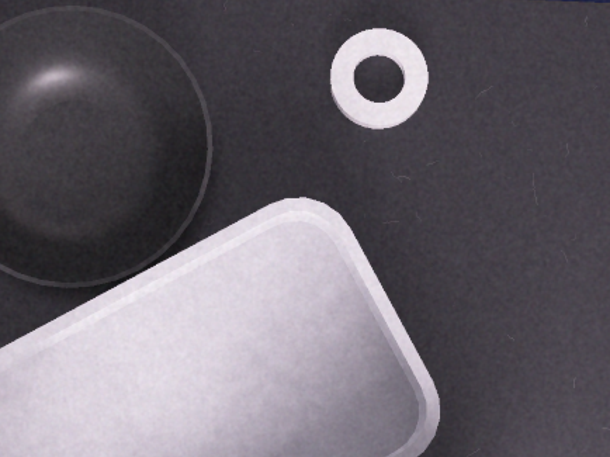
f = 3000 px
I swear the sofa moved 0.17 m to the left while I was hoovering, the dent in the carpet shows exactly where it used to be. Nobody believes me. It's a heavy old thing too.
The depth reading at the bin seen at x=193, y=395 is 1.83 m.
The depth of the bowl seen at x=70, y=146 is 1.84 m.
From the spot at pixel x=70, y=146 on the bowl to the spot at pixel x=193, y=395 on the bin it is 0.17 m.
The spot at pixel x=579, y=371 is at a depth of 1.84 m.
